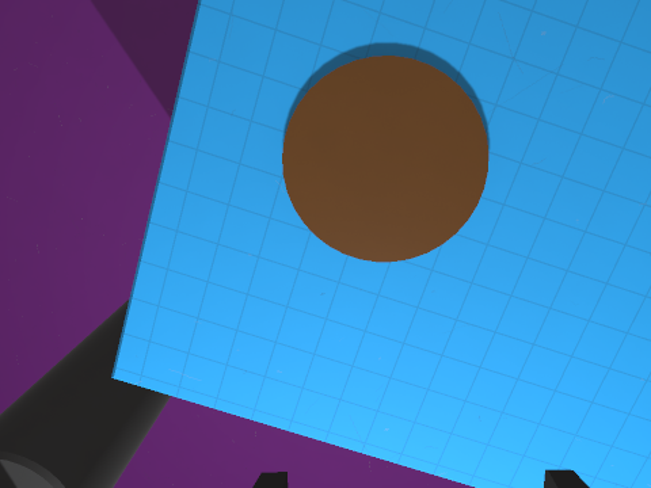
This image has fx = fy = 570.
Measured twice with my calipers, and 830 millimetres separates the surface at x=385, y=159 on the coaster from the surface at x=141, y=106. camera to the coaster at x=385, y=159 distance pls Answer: It's 256 millimetres away.
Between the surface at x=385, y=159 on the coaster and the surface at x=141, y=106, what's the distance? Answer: 830 millimetres
